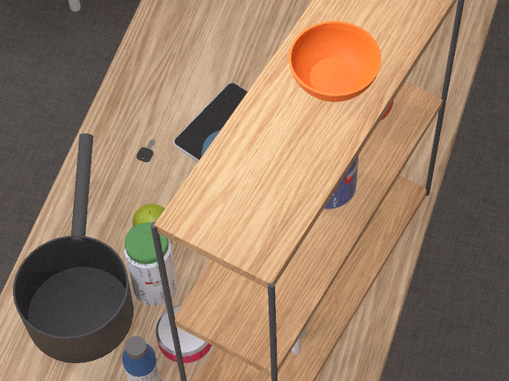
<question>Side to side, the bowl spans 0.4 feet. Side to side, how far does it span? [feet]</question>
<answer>0.4 feet</answer>
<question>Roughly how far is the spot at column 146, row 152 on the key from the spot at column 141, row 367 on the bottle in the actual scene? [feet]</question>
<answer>1.6 feet</answer>
